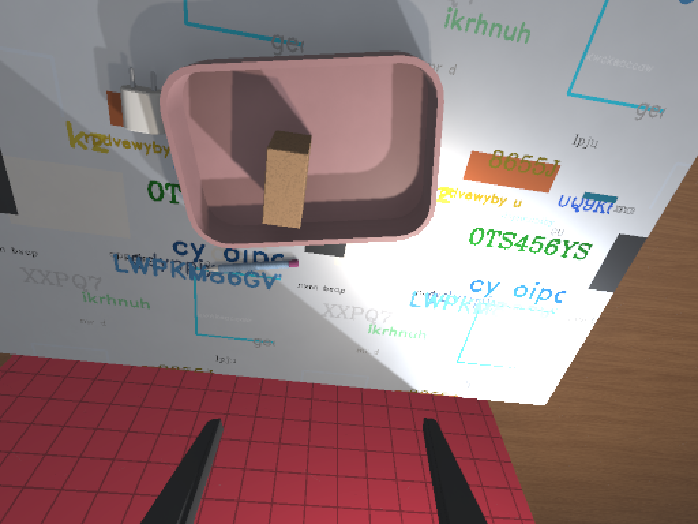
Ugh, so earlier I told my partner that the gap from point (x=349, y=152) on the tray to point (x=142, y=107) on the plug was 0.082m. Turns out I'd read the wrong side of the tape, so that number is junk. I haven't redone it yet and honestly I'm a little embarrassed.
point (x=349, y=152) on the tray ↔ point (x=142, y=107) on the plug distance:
0.2m
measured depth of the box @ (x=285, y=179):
0.373m
